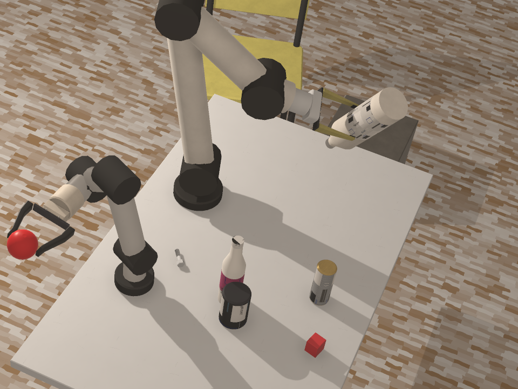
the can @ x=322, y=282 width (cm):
5
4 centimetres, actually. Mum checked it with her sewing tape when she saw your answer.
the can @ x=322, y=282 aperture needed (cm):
4
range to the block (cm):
182
